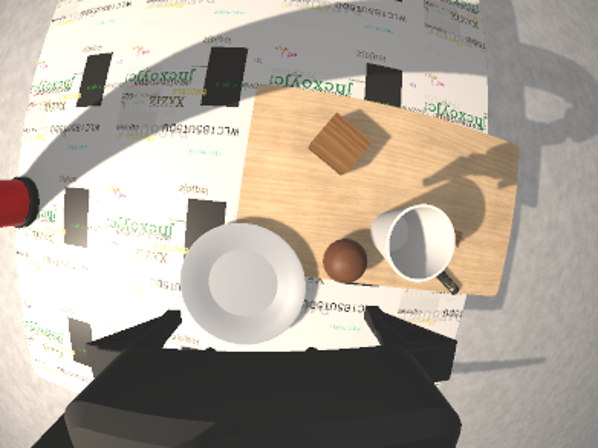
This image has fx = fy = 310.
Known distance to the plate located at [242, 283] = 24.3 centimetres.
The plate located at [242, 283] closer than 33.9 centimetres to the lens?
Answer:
Yep
